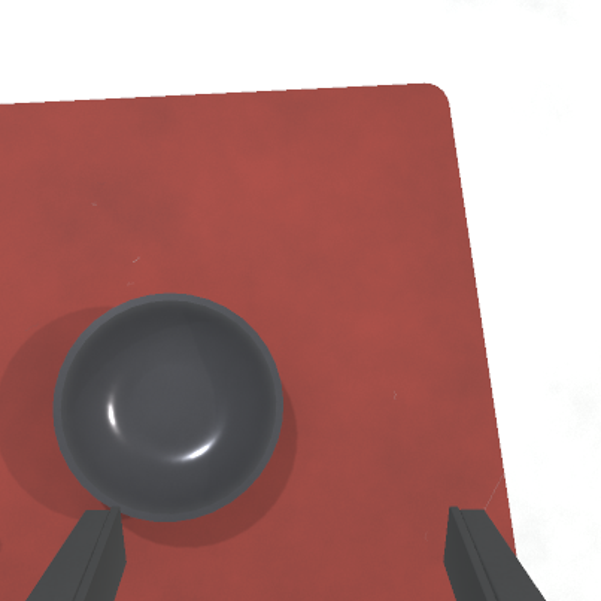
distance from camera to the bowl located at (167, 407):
10.8 inches
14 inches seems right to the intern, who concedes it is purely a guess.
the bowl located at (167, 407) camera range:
10.8 inches
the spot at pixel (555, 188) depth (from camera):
13.1 inches
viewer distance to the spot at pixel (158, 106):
11.6 inches
